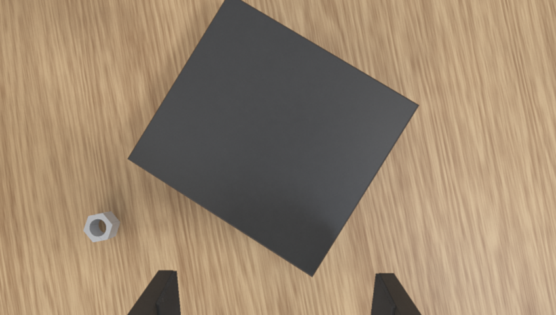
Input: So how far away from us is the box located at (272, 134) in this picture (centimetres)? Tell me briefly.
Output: Looks like 12.3 centimeters.
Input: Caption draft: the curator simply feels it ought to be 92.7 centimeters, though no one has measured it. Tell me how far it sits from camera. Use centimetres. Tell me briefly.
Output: 12.3 centimeters.
